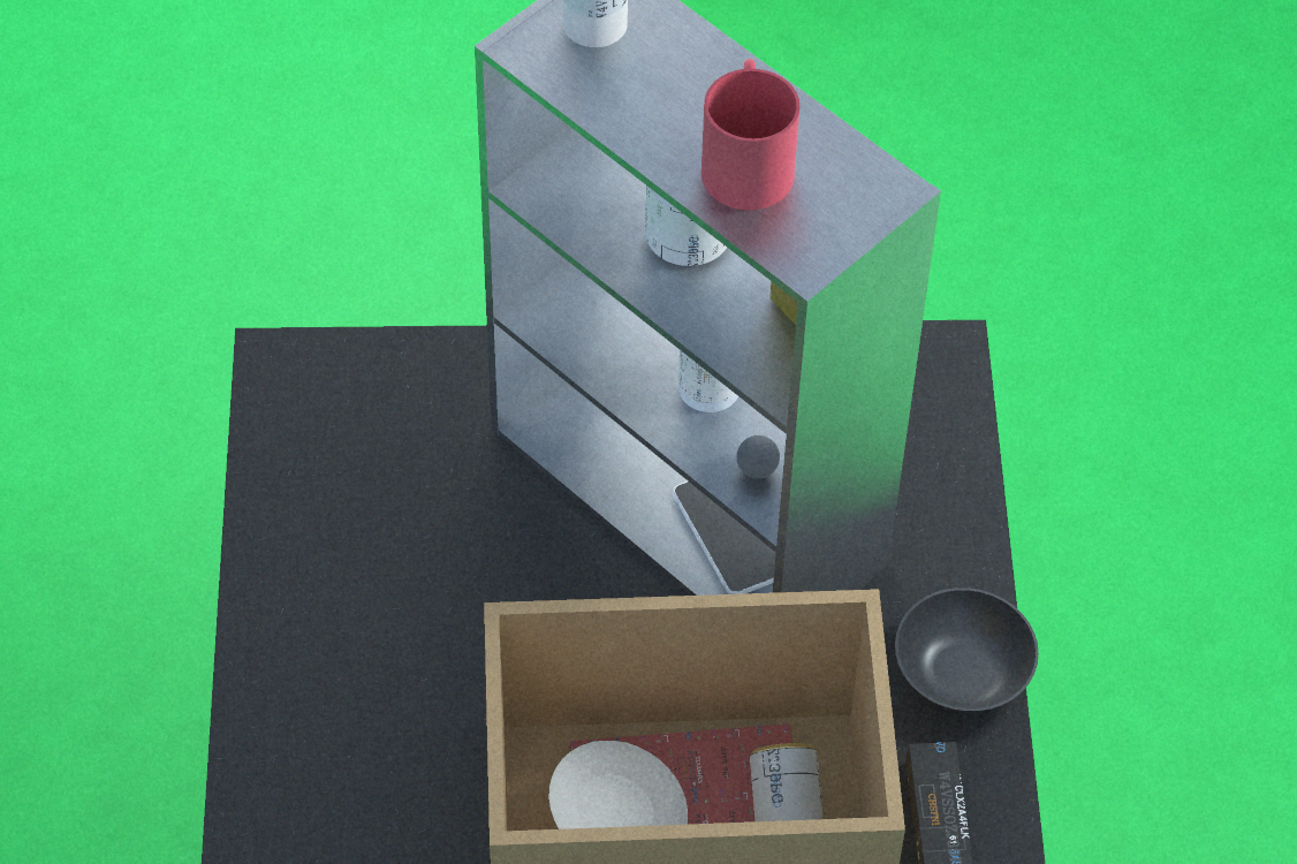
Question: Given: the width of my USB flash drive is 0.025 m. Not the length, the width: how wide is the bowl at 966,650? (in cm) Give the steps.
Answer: Distance: about 323.5 cm
Opposite edges: (919, 601), (1014, 697)
Size in the image = sqrt((1014 - 919)^2 + (697 - 601)^2) = 135 px
Focal length: about 3160 px
Real size = distance * size in the image / focal length = 323.5 * 135 / 3160 = 13.8 cm
